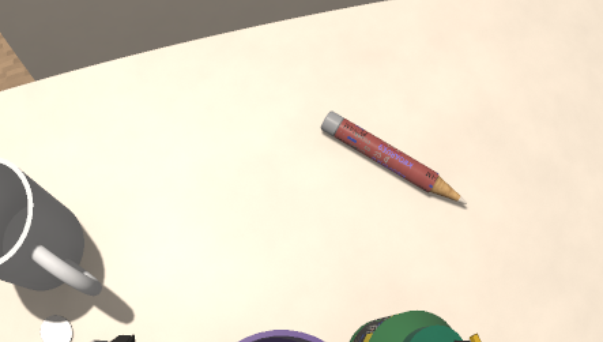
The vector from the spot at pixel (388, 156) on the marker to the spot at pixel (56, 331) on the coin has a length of 256 millimetres.
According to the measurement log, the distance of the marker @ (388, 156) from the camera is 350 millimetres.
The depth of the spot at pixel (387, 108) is 379 millimetres.
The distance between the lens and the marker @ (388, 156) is 350 millimetres.
